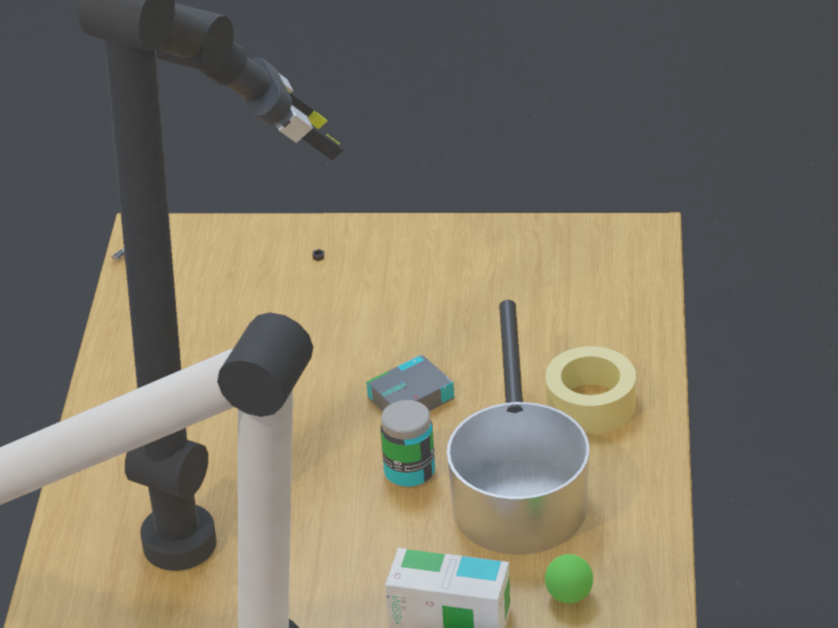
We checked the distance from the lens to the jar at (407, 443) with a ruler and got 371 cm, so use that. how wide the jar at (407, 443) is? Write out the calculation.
Depth ~ 371.0 cm (your figure)
Endpoints: (382, 445), (433, 441)
Span in the image = sqrt((433 - 382)**2 + (445 - 441)**2) = 51 px
Focal length ~ 2340 px
Real span = depth * span in the image / focal length = 371.0 * 51 / 2340 = 8.1 cm
